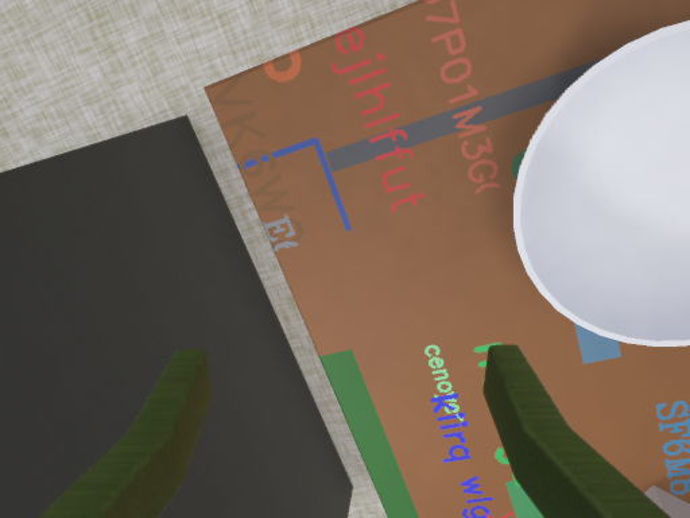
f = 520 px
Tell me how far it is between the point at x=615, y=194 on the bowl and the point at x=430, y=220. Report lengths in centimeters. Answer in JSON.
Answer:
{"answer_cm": 9.2}
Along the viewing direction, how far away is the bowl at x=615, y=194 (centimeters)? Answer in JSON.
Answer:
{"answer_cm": 25.7}
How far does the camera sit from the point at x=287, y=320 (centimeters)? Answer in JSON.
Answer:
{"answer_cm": 108.5}
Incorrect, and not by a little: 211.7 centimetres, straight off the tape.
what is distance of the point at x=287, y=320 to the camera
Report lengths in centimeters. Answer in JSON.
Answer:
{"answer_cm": 211.7}
